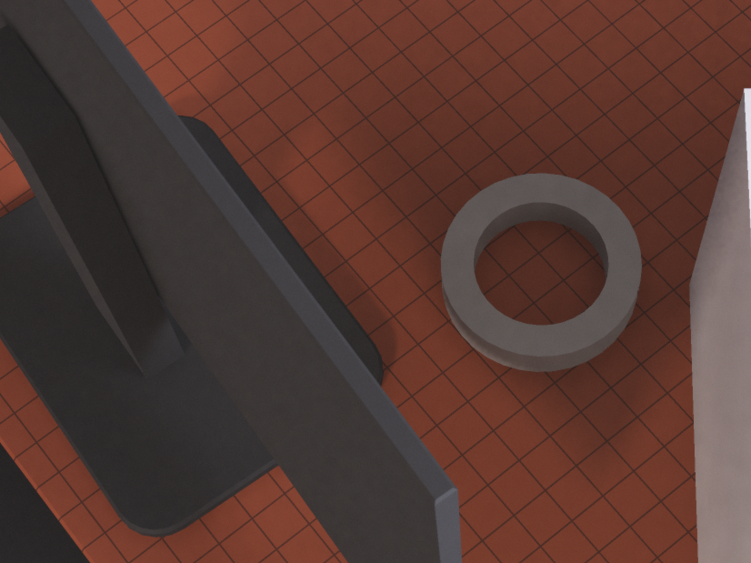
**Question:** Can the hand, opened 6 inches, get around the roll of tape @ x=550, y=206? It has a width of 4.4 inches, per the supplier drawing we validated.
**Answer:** yep

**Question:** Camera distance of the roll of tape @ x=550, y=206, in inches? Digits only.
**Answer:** 37.8

